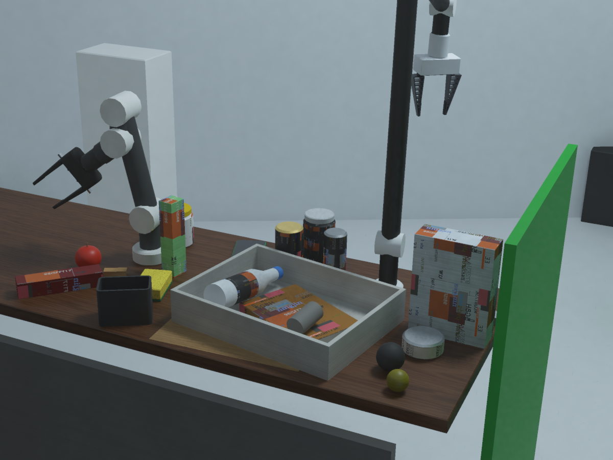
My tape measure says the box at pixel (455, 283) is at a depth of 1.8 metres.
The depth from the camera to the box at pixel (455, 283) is 1.8 metres.
